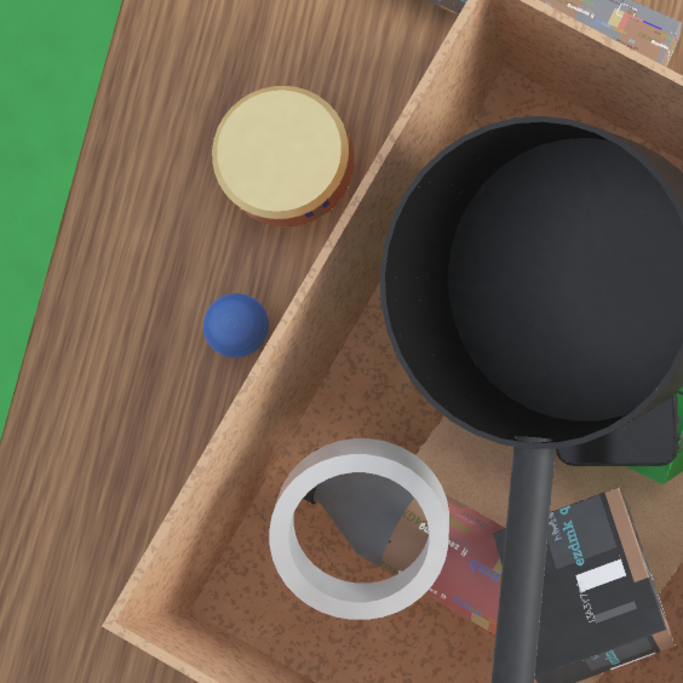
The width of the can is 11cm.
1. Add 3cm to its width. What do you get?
14cm
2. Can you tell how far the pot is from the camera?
122.1cm
